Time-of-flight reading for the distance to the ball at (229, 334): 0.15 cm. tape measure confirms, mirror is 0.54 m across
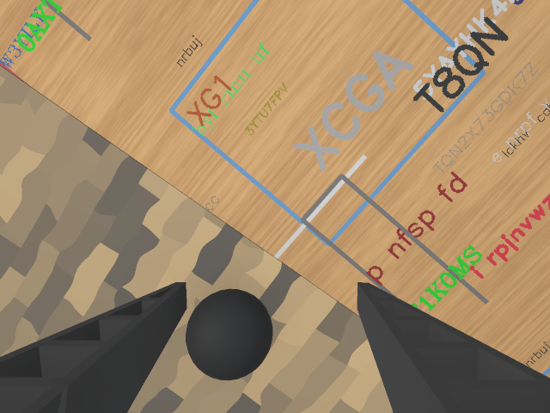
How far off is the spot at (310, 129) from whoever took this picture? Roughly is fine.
0.17 m

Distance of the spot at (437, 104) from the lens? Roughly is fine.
0.17 m

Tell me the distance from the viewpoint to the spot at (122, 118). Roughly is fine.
0.18 m

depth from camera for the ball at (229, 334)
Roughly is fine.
It looks closer to 0.15 m, so I'd double-check that 0.15 cm.

